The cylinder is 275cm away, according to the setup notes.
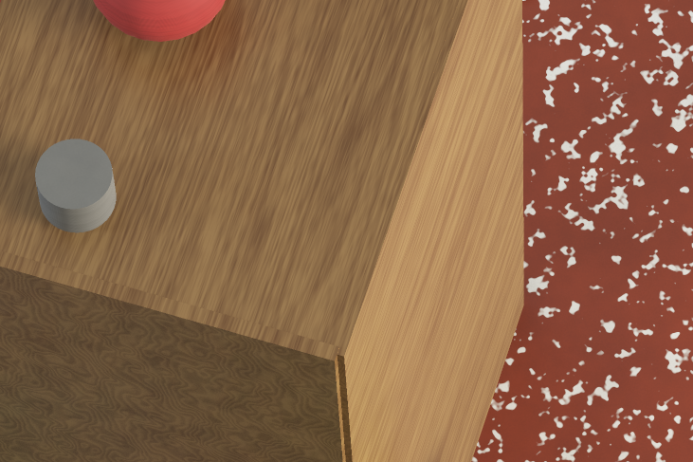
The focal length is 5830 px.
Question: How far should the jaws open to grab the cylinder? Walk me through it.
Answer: Depth ≈ 275.0 cm (your figure)
Edge pixels: (38, 192), (113, 179)
Apparent size = √((113 − 38)² + (192 − 179)²) = 76 px
Actual size = depth × apparent size ÷ focal length = 275.0 × 76 ÷ 5830 = 3.6 cm
